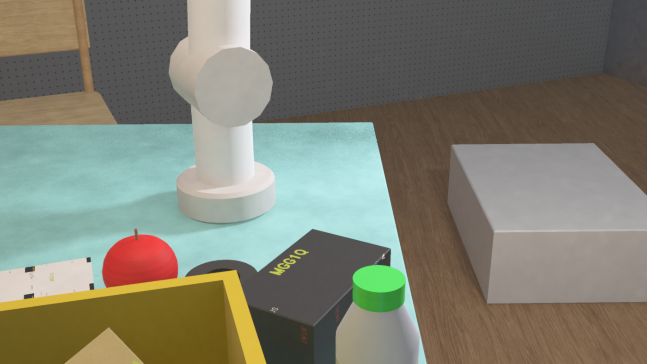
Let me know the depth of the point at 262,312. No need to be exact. 0.48m
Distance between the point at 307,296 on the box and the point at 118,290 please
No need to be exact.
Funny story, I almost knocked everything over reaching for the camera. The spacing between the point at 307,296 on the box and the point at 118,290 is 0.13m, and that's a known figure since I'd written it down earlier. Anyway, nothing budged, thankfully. 0.13m
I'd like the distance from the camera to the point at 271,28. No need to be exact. 3.3m
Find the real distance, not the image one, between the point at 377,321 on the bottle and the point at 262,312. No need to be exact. 0.1m
